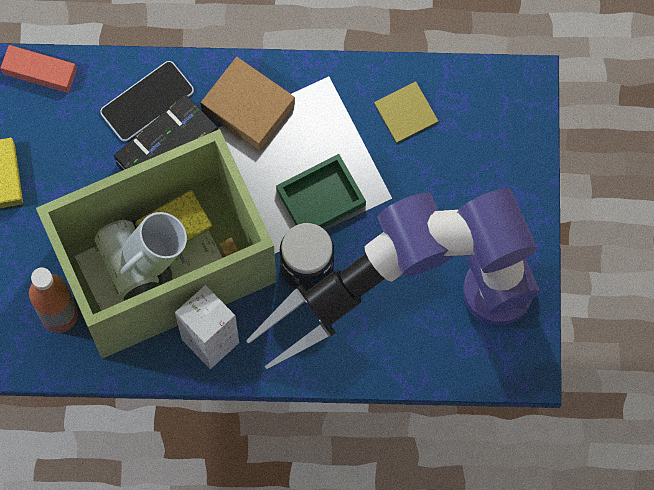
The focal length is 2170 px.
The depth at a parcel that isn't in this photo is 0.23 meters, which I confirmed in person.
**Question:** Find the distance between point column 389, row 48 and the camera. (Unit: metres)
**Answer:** Approximately 4.53 meters.

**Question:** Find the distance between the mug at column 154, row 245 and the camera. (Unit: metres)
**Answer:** It's 3.34 meters away.

